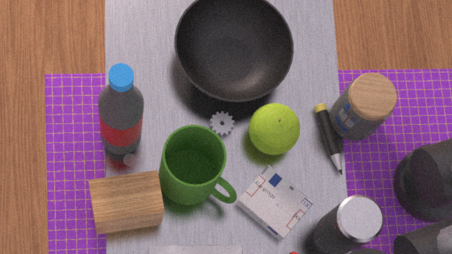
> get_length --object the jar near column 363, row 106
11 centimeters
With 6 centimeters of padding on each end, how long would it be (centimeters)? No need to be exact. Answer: 23 centimeters
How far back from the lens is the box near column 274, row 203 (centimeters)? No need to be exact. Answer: roughly 106 centimeters
